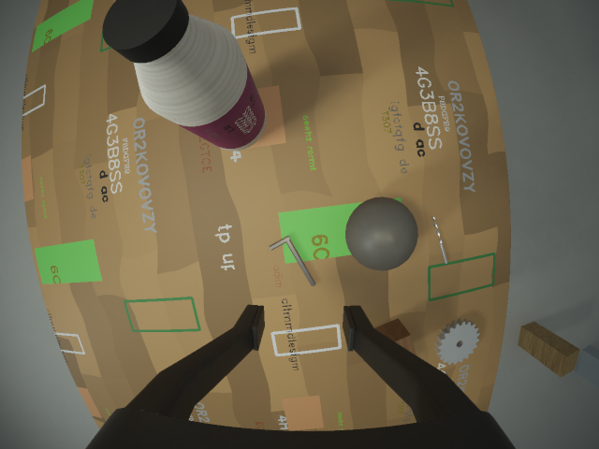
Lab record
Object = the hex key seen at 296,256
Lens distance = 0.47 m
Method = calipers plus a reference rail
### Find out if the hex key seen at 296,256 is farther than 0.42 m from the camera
yes

